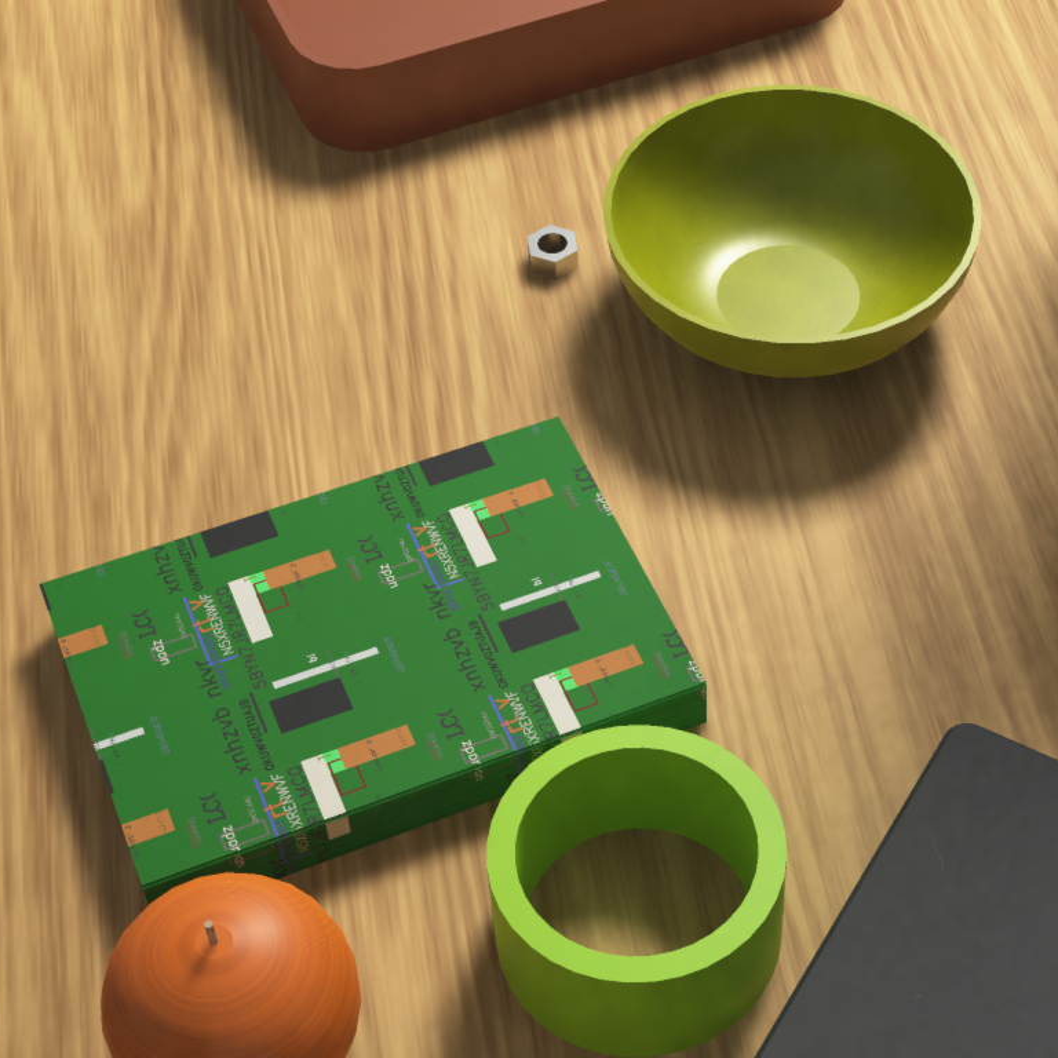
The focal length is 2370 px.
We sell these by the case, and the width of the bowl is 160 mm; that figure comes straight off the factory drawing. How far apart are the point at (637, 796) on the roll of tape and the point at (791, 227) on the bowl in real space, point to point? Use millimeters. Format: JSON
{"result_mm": 326}
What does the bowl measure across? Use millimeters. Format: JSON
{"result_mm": 160}
